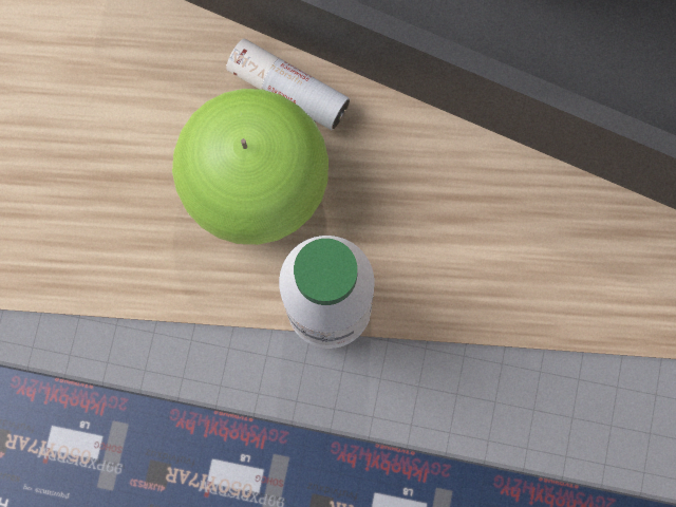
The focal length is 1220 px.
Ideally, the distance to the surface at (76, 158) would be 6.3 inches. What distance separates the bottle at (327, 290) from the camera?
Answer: 22.4 inches.
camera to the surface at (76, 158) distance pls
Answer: 27.5 inches.
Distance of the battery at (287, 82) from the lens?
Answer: 26.9 inches.
